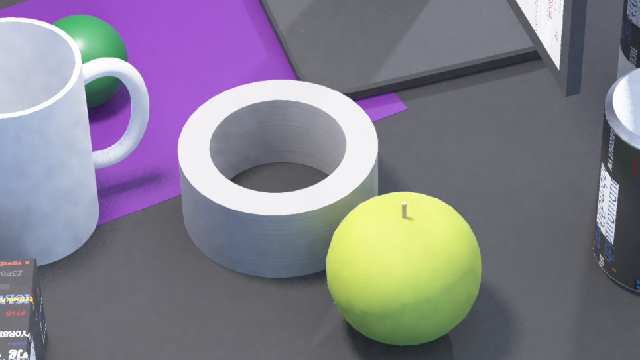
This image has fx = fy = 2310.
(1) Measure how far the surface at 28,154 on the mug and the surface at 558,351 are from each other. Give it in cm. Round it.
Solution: 30
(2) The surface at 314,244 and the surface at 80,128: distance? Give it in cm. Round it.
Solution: 14
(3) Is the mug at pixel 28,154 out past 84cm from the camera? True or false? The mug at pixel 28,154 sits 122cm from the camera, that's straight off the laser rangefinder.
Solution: True
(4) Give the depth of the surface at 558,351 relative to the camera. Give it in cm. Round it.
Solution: 122
